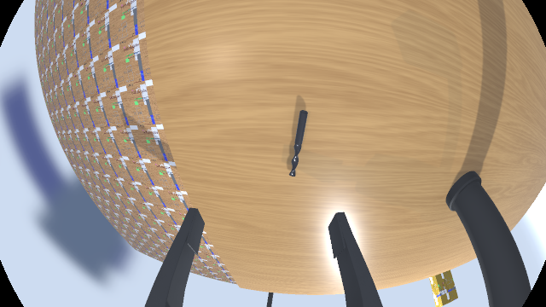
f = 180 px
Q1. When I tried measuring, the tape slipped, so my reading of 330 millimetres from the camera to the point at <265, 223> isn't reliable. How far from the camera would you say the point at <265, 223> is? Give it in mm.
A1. About 306 millimetres.

